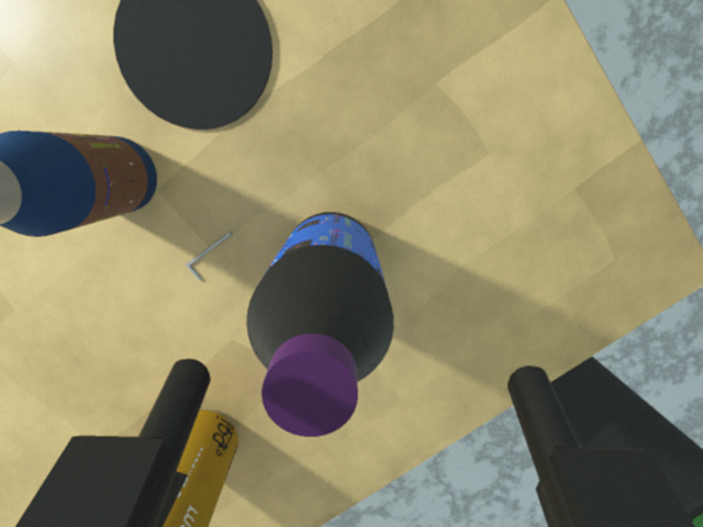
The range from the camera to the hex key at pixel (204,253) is 30 centimeters.
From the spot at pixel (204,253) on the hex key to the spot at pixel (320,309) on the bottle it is 18 centimeters.
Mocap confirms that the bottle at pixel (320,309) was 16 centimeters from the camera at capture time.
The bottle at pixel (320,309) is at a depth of 16 centimeters.
